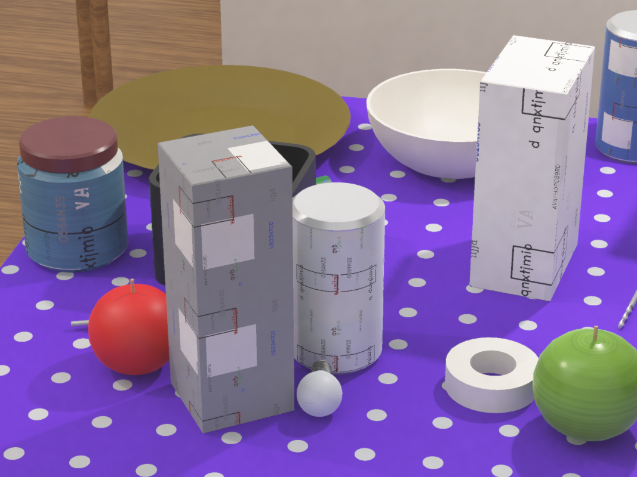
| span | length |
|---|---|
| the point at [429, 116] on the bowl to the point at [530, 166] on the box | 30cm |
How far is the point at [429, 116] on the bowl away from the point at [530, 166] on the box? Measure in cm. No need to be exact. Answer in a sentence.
I get 30cm.
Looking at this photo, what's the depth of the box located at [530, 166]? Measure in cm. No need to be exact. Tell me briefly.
116cm from the camera.
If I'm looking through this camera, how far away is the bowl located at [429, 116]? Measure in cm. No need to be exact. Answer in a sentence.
The camera is 145cm from the bowl located at [429, 116].
